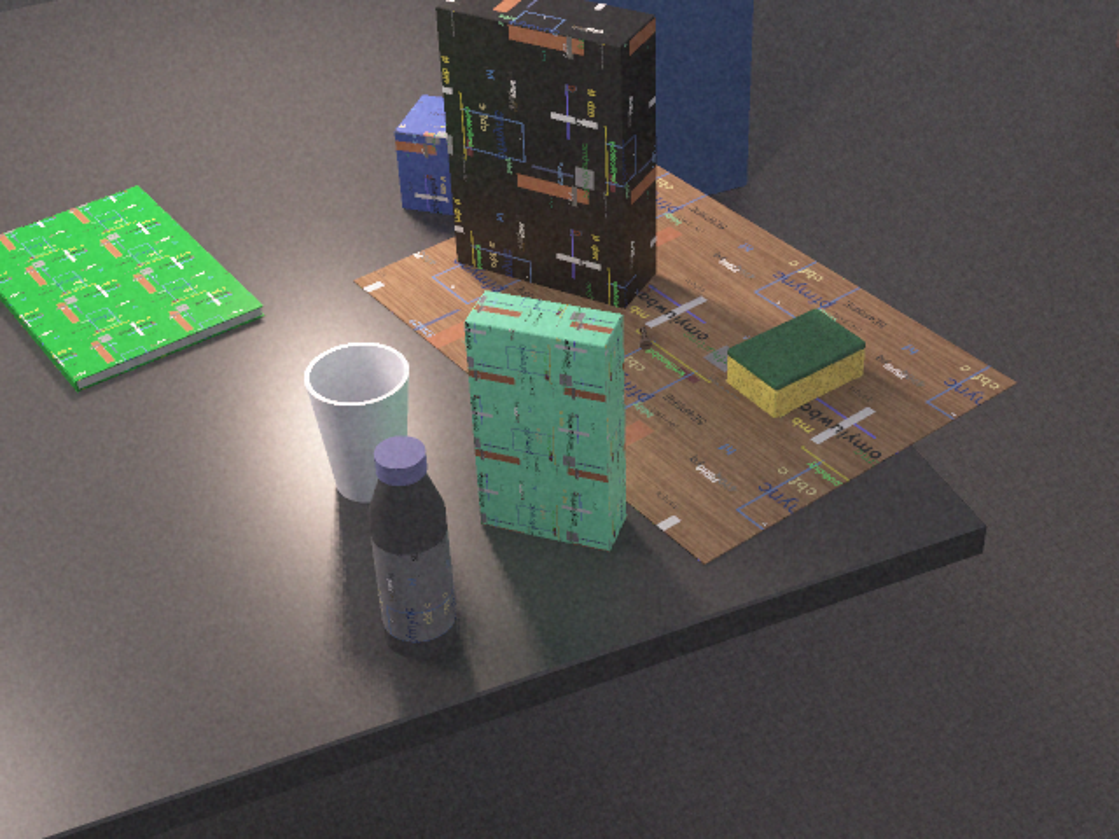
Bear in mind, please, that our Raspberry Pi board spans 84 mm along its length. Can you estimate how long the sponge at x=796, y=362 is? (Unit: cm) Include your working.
Distance ≈ 127.4 cm
Endpoints: (737, 390), (854, 334)
Apparent size = √((854 − 737)² + (390 − 334)²) = 130 px
Focal length ≈ 1750 px
Physical size = distance × apparent size ÷ focal length = 127.4 × 130 ÷ 1750 = 9.5 cm
